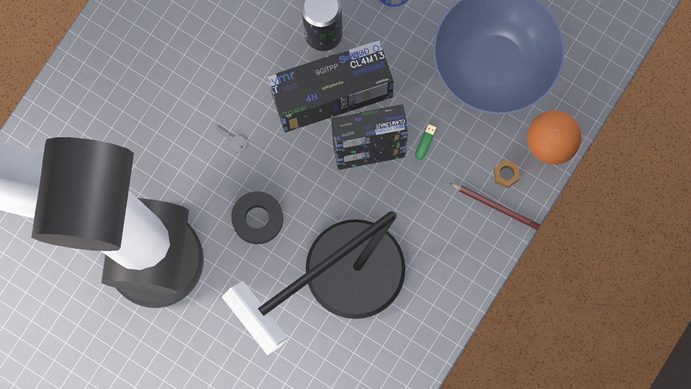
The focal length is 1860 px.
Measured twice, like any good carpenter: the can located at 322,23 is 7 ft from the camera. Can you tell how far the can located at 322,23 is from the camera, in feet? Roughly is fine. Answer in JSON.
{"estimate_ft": 7}
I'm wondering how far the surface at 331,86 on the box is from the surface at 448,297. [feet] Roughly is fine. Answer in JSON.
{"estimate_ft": 1}
